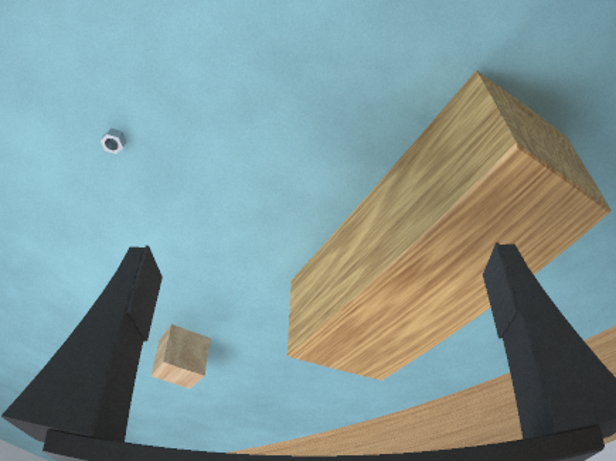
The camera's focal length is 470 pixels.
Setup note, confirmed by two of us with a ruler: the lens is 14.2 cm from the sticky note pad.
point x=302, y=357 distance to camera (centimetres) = 22.6
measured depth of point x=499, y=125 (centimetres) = 14
